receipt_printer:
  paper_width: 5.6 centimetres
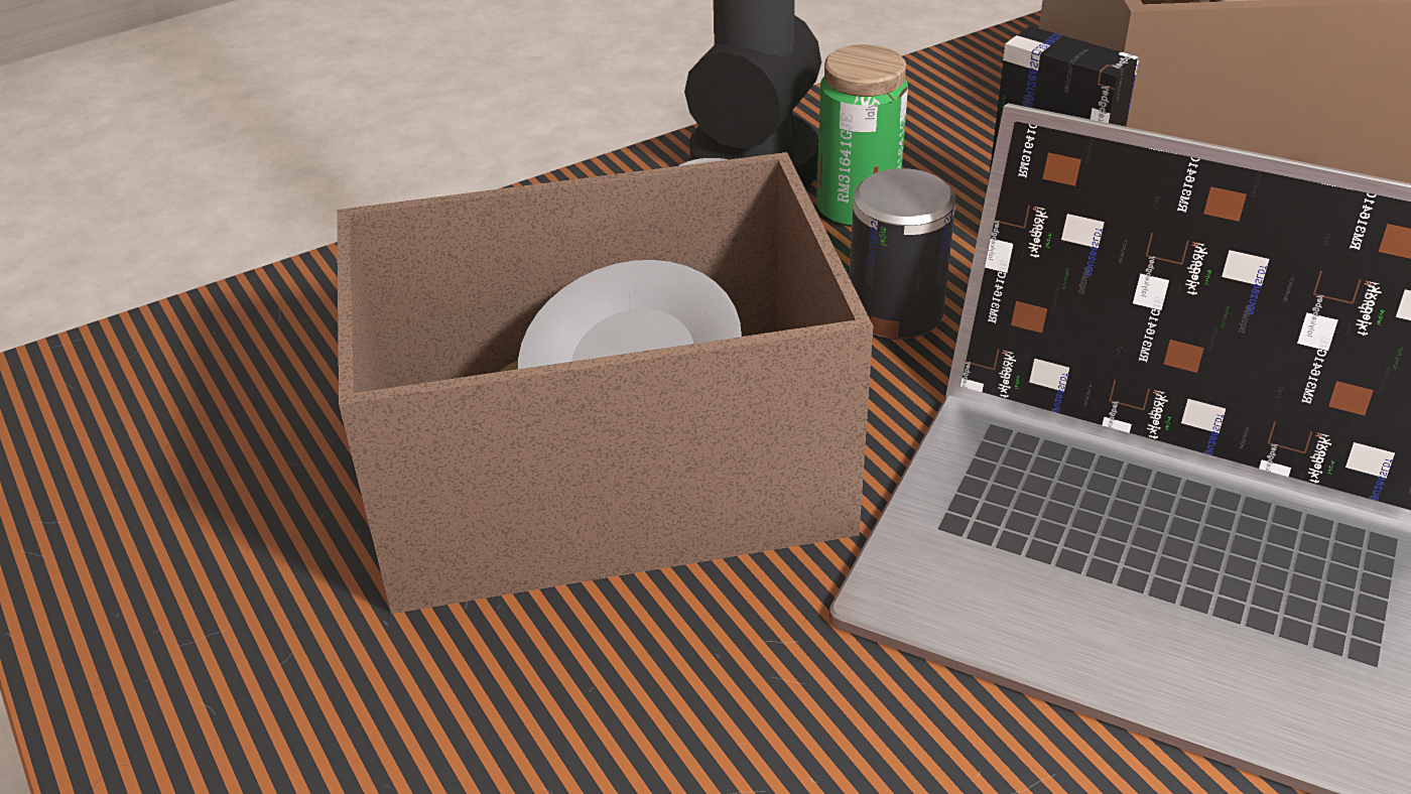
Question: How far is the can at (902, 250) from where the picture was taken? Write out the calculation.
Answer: Actual size ~ 12.7 cm
Edge pixels: (897, 339), (905, 168)
Size in the image = sqrt((905 - 897)**2 + (339 - 168)**2) = 171 px
Focal length ~ 1410 px
Distance = focal length * actual size / size in the image = 1410 * 12.7 / 171 = 104.7 cm
